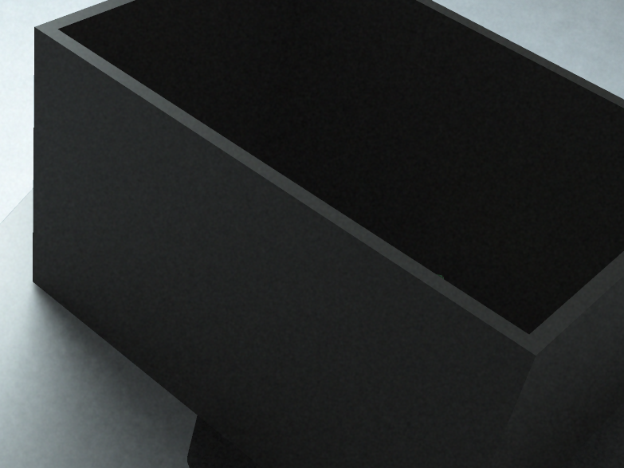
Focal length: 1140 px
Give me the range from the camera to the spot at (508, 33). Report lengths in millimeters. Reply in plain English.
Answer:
Close to 2636 mm.
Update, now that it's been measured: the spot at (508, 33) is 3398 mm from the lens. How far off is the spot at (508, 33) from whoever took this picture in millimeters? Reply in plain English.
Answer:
It's 3398 mm away.
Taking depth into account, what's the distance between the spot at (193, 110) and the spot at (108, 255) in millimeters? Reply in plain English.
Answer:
215 mm
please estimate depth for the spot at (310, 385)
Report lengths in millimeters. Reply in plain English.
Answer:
886 mm.
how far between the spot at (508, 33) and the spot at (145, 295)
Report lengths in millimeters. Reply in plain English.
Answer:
2599 mm
